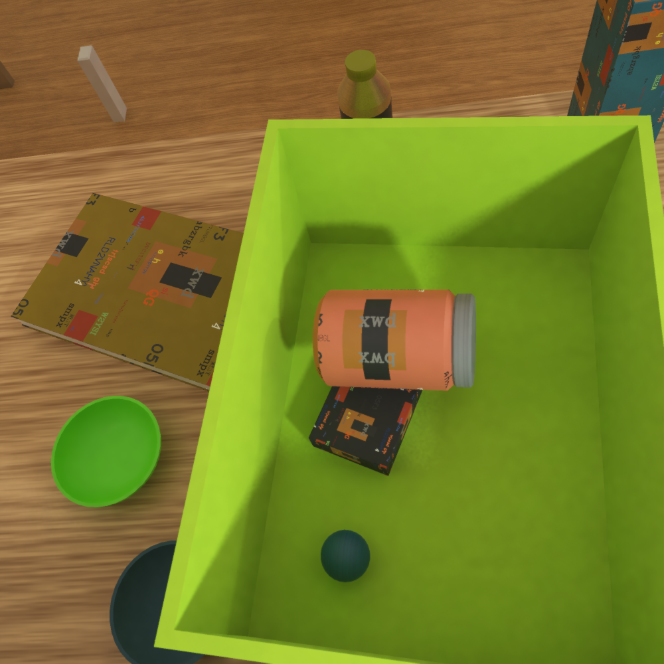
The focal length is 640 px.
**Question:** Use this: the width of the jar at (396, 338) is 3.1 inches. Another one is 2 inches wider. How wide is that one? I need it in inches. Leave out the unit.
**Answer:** 5.1

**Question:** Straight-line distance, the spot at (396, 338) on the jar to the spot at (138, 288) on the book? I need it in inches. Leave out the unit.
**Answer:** 12.2

